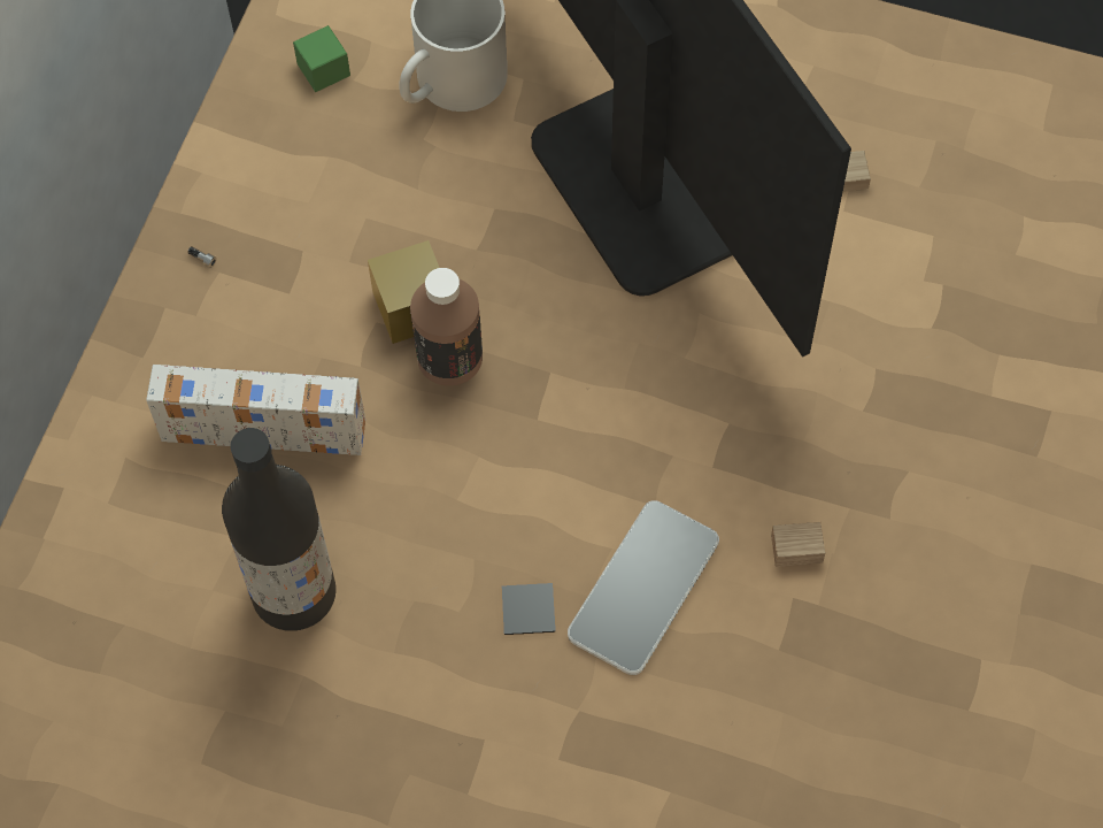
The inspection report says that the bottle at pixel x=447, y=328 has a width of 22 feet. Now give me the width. It looks closer to 0.2 feet, so I'd double-check that 22 feet.
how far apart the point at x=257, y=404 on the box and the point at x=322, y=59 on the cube 1.3 feet
